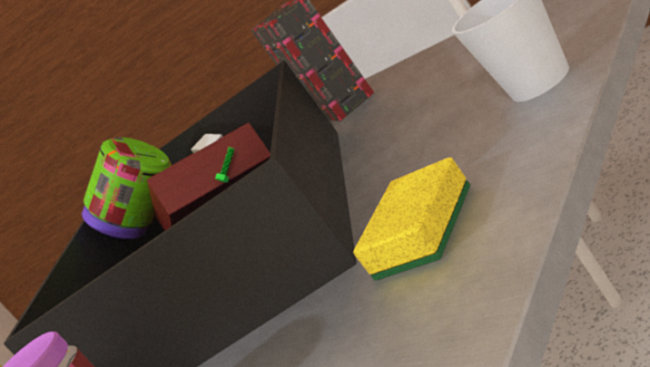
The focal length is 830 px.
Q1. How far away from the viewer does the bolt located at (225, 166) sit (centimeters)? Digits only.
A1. 92

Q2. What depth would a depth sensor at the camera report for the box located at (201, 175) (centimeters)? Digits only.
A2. 92.7

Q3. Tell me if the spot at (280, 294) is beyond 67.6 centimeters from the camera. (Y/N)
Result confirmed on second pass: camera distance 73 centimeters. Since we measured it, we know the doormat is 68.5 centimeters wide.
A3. Y

